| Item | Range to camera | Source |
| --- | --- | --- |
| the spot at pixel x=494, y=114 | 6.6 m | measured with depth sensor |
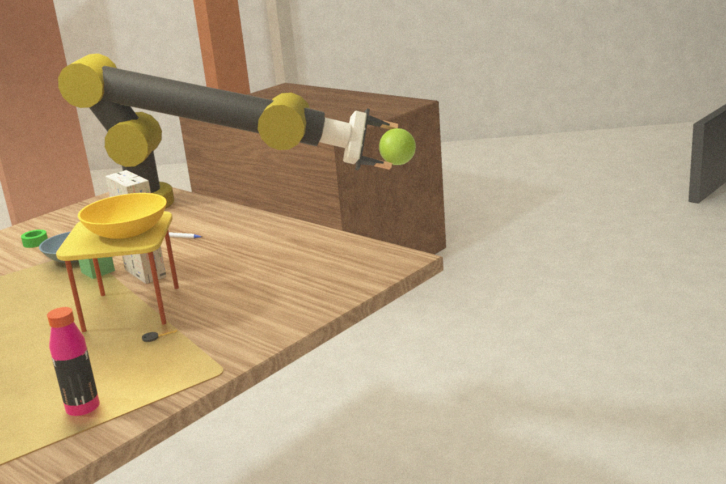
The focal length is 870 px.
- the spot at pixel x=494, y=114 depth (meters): 6.6
